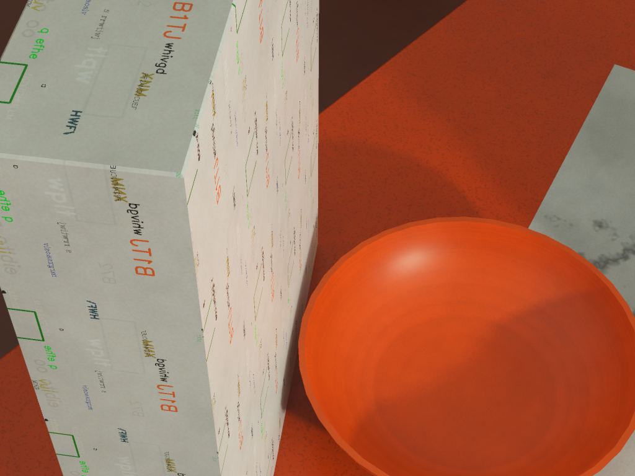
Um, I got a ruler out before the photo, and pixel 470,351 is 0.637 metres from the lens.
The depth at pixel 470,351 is 0.637 metres.
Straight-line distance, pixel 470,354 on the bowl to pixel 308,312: 0.095 metres.
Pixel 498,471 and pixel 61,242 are 0.327 metres apart.
